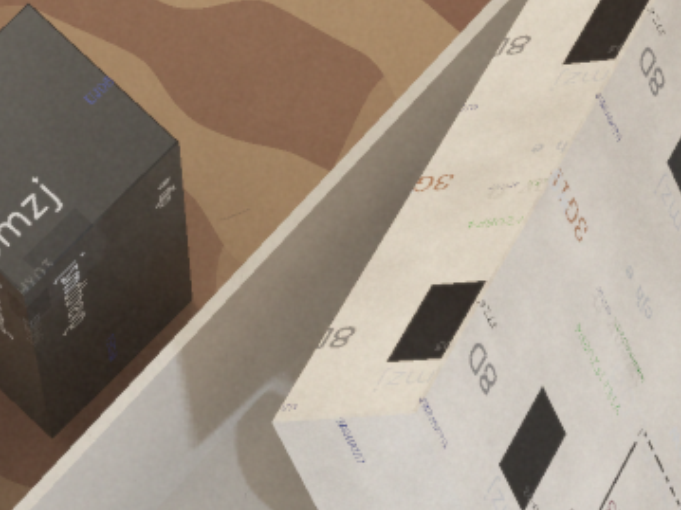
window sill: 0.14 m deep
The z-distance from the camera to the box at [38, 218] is 1.66 m.
